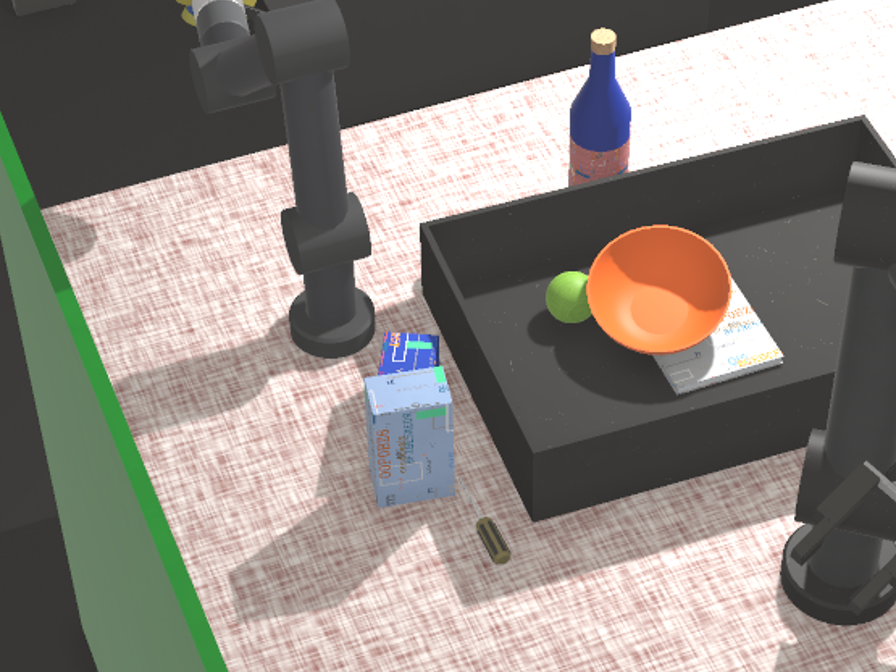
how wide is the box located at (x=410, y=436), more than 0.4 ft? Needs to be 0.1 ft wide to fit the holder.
no
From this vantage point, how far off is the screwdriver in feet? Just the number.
8.9
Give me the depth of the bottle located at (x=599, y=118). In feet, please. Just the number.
9.7
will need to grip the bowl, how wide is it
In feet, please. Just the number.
0.6
